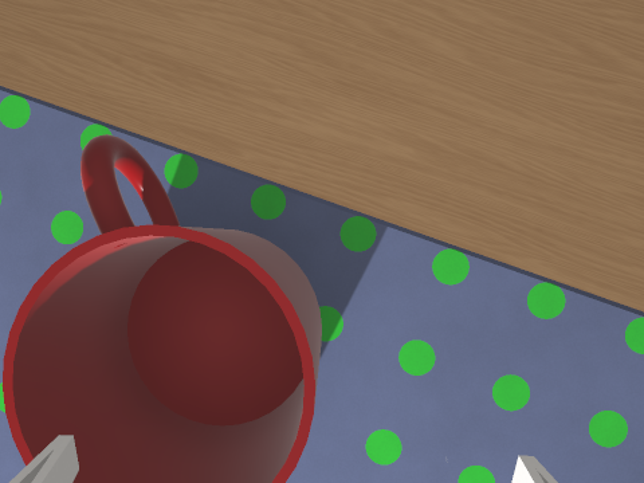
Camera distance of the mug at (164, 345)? The mug at (164, 345) sits about 20.9 centimeters away.
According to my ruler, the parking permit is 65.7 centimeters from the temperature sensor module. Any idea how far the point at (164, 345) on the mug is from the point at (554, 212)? Estimated: 77.1 centimeters.
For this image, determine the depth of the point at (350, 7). I'd say 83.5 centimeters.
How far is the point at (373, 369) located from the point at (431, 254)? About 5.4 centimeters, straight-line.
